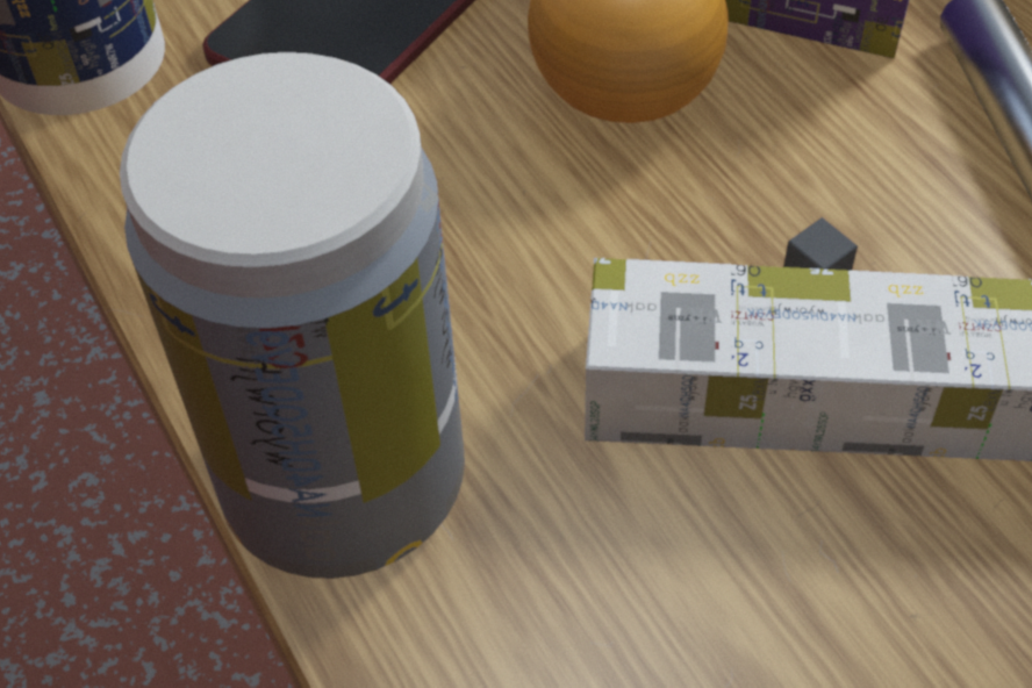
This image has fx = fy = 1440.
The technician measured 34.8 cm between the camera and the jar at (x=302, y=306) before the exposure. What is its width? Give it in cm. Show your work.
Depth = 34.8 cm (from the question)
Edge pixels: (169, 363), (444, 265)
Span in the image = sqrt((444 - 169)**2 + (363 - 265)**2) = 292 px
Real span = depth * span in the image / focal length = 34.8 * 292 / 1440 = 7.1 cm
